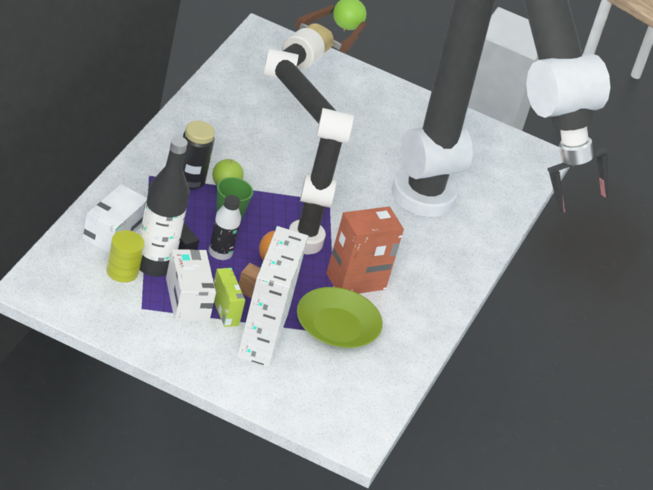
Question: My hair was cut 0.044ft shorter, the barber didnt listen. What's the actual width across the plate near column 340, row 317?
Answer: The plate near column 340, row 317: about 0.5ft.

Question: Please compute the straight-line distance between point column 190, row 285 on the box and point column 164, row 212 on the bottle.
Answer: Just about 0.5ft.

